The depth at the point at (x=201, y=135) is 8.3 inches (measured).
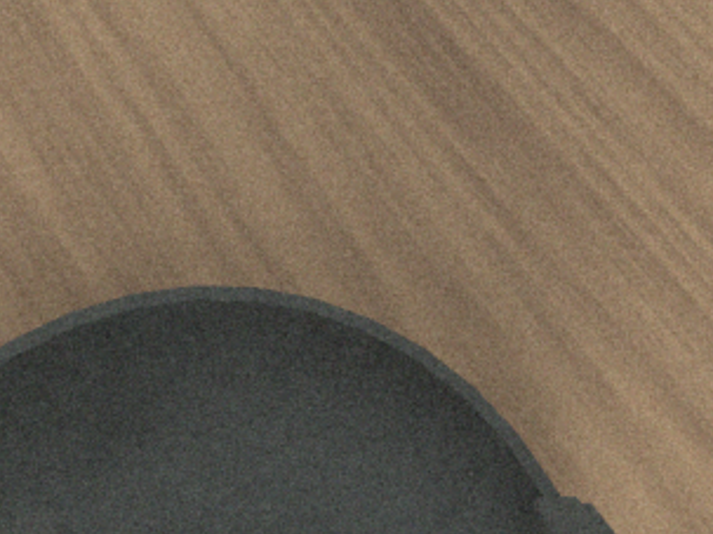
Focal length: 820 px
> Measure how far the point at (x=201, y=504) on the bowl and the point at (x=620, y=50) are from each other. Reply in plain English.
7 inches
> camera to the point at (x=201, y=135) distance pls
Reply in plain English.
8.3 inches.
